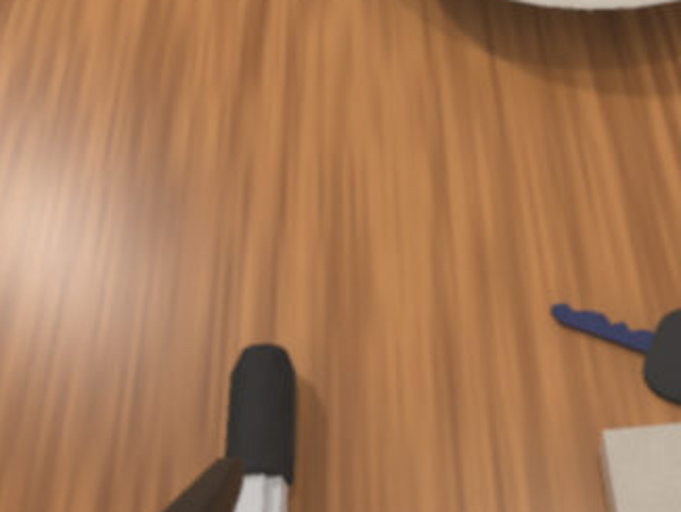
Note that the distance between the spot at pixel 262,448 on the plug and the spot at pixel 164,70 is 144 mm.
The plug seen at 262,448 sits 200 mm from the camera.
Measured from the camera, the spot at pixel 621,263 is 227 mm away.
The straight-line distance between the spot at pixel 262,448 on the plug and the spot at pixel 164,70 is 144 mm.
